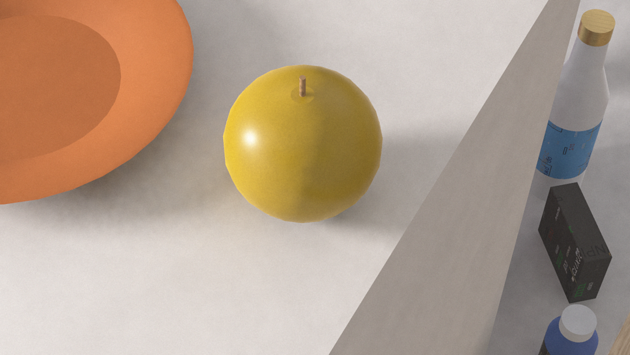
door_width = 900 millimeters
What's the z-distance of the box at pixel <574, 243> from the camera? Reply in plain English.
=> That's 1016 millimeters.
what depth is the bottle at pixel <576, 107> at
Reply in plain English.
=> The camera is 1019 millimeters from the bottle at pixel <576, 107>.
